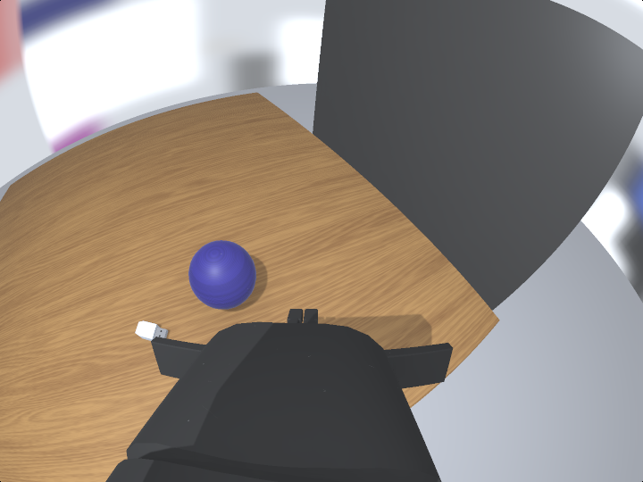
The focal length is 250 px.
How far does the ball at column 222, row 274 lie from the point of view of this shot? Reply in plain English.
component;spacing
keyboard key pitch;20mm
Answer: The distance between the lens and the ball at column 222, row 274 is 196mm.
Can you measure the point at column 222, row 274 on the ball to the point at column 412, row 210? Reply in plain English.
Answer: Taking depth into account, the point at column 222, row 274 on the ball and the point at column 412, row 210 are 587mm apart.
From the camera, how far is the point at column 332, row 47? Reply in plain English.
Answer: The range from the camera to the point at column 332, row 47 is 672mm.
